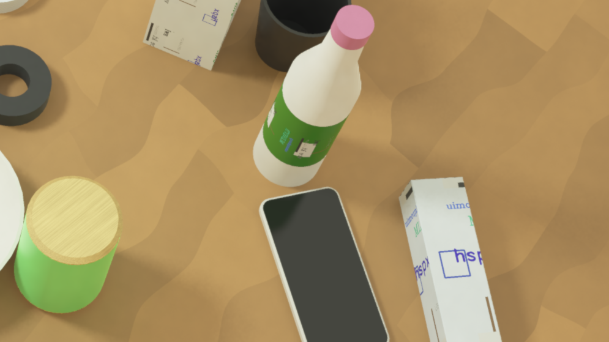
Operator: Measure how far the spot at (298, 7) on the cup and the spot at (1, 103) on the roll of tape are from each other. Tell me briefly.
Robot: About 0.28 meters apart.
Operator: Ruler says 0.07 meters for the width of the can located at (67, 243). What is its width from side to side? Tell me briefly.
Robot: You said it's 0.07 meters.
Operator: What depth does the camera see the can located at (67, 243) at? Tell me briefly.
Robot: That's 1.27 meters.
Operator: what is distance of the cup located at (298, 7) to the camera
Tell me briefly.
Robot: It's 1.52 meters away.
